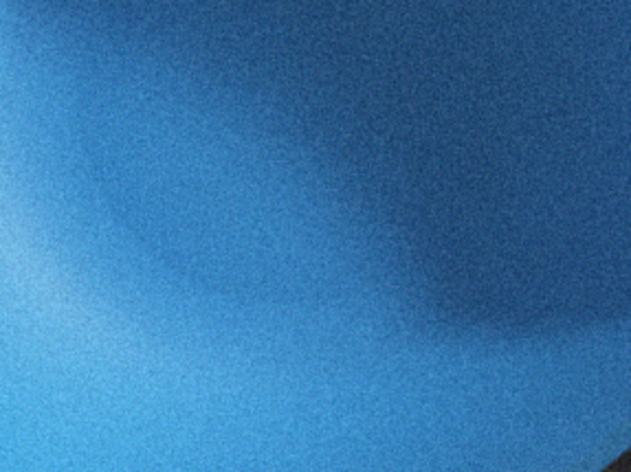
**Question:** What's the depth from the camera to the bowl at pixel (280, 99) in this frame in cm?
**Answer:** ~56.8cm.

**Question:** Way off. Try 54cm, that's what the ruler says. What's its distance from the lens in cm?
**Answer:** 54cm.

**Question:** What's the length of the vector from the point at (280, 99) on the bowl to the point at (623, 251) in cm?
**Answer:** ~5.2cm.

